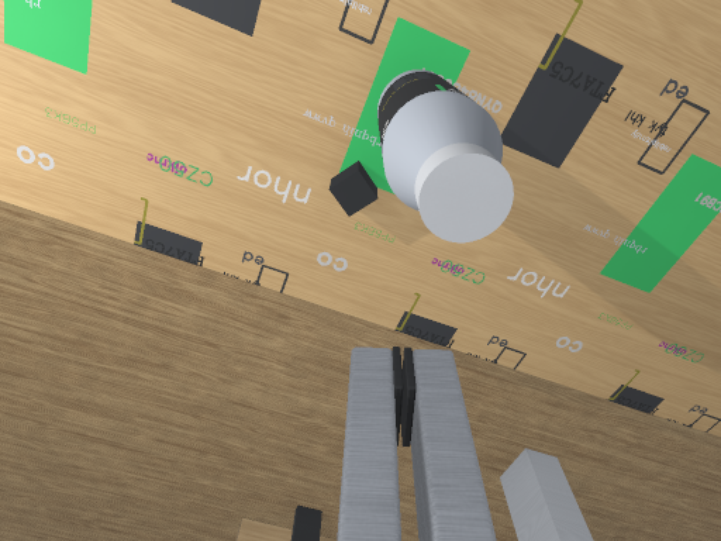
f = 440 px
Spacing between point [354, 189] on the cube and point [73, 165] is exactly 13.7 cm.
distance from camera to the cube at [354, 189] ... 19.9 cm
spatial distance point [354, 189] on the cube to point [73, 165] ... 13.7 cm
